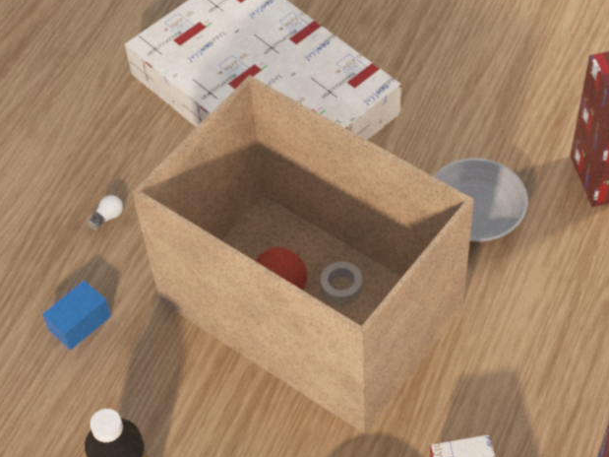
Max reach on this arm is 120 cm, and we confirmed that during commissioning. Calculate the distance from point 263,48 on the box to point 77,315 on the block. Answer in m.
~0.44 meters

